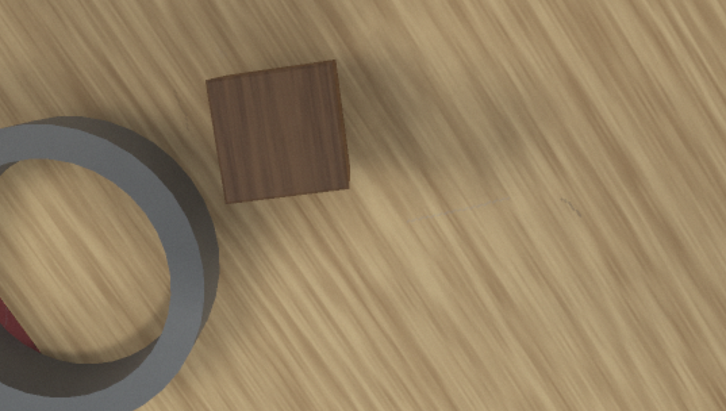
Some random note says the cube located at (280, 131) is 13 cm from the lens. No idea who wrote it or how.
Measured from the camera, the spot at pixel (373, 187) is 22.9 cm away.
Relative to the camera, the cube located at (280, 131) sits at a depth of 18.9 cm.
